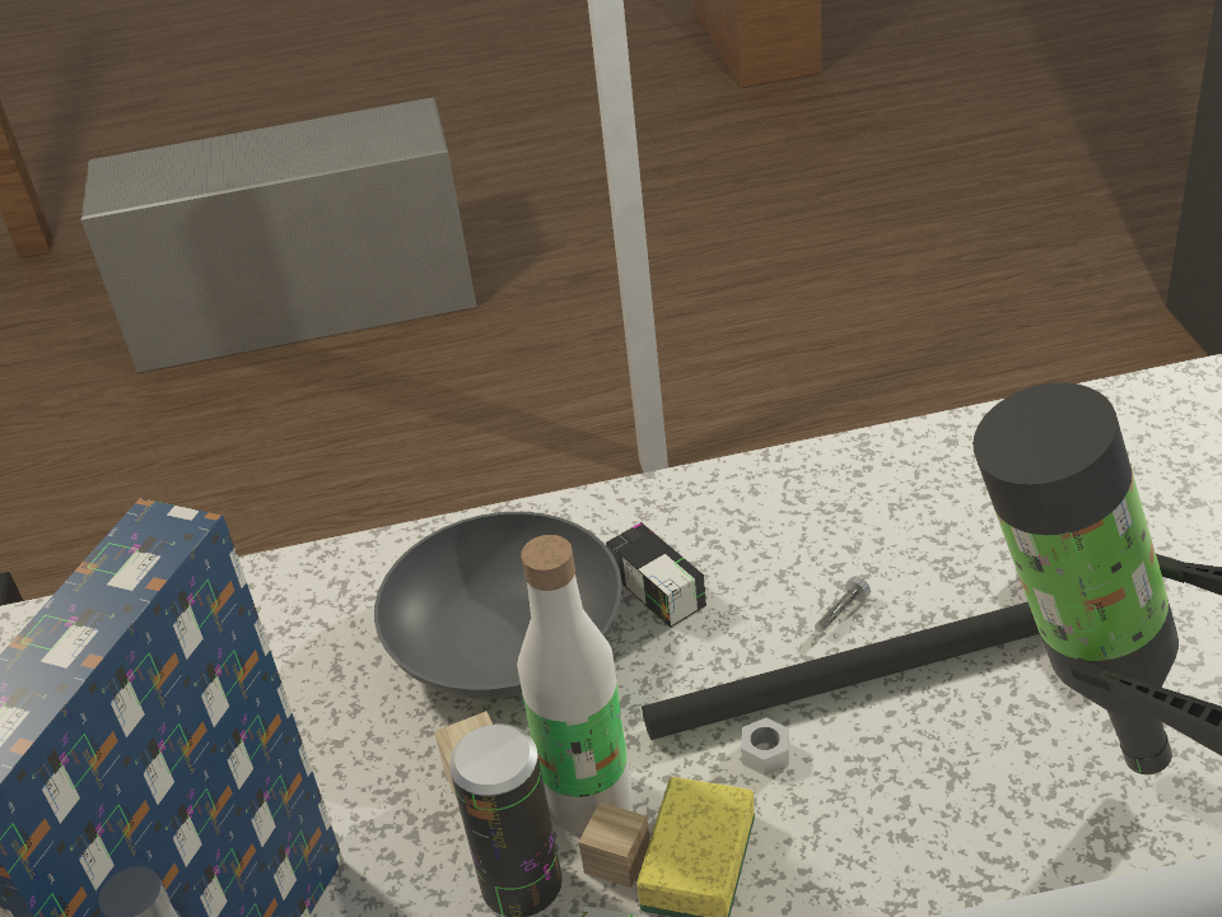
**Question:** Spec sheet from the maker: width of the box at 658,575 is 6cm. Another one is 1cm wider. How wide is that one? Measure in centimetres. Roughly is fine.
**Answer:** 7cm

